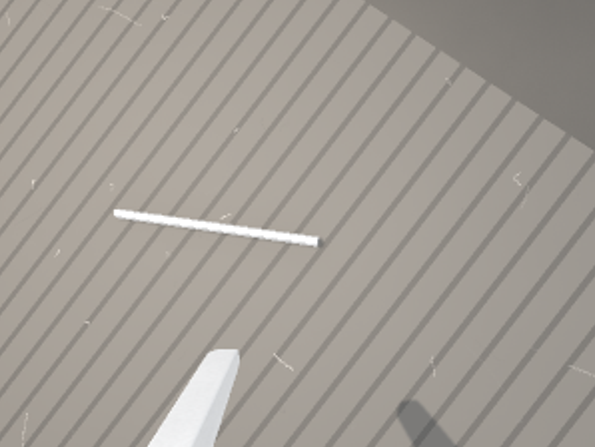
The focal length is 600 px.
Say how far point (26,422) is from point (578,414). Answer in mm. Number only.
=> 177
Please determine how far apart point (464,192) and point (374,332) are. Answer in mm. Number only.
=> 51
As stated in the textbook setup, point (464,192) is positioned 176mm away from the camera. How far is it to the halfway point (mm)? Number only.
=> 88
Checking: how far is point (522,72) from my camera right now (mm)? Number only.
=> 177
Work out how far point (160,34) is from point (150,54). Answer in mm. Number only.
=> 8
